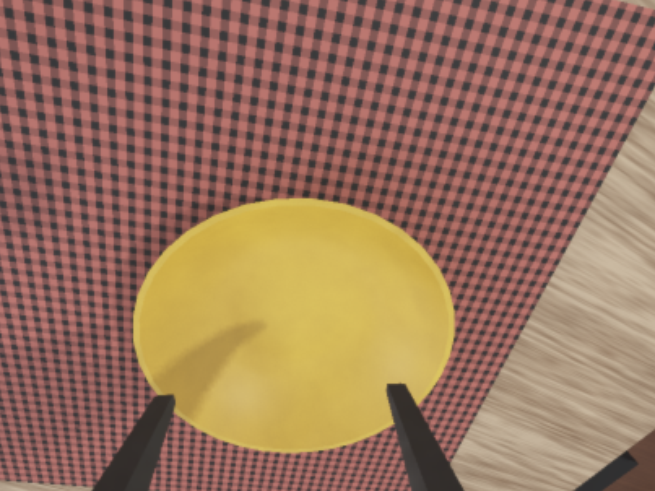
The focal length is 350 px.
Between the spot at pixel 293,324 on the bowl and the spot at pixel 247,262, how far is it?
1.9 inches

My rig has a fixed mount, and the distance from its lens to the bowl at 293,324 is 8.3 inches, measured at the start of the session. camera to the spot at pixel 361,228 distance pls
6.5 inches

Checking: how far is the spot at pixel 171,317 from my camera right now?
7.1 inches

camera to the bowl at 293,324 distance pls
8.3 inches

